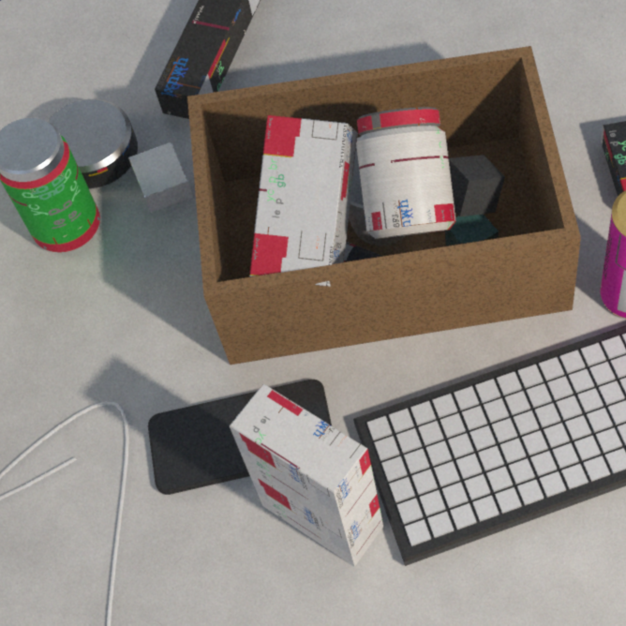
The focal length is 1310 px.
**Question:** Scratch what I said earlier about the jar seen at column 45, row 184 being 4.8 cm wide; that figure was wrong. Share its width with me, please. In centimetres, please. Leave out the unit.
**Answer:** 6.1

